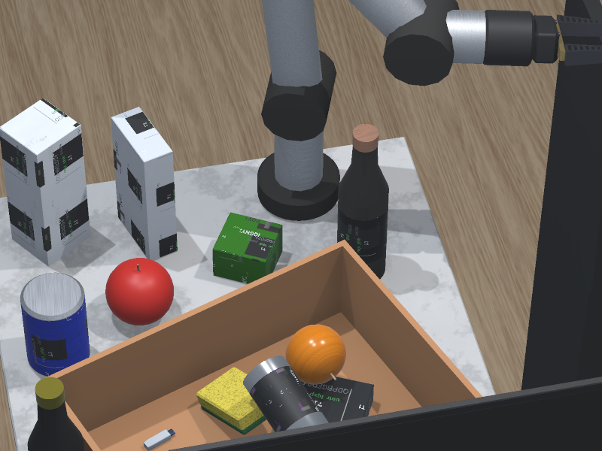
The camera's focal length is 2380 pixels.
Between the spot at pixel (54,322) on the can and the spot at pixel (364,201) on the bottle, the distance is 0.39 m.
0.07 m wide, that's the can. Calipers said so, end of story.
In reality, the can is 0.07 m wide.
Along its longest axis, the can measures 0.11 m.
